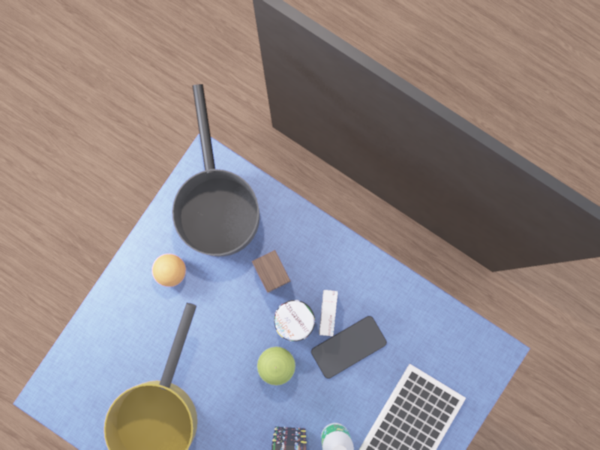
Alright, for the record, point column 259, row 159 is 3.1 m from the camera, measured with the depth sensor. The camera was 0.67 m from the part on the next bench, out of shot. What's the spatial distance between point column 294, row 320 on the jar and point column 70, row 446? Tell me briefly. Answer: Straight-line distance, point column 294, row 320 on the jar to point column 70, row 446: 1.5 m.
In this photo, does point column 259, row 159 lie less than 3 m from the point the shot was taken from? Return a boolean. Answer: False
